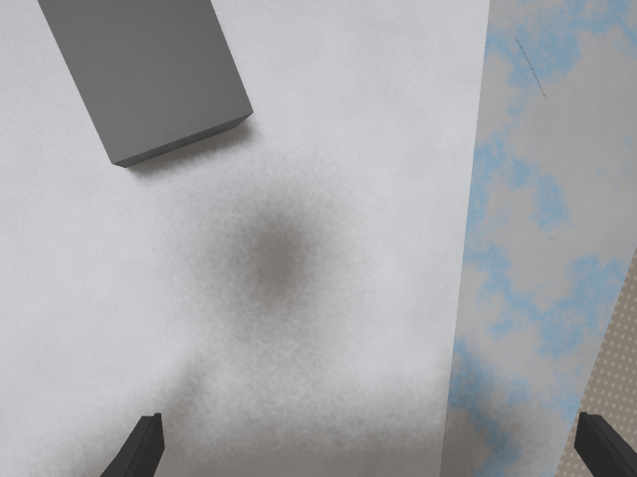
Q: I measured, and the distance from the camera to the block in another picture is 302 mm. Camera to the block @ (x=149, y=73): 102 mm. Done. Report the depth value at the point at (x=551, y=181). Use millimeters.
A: 169 mm.
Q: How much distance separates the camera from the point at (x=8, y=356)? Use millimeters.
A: 130 mm from the camera.
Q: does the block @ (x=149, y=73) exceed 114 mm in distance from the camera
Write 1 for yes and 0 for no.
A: 0
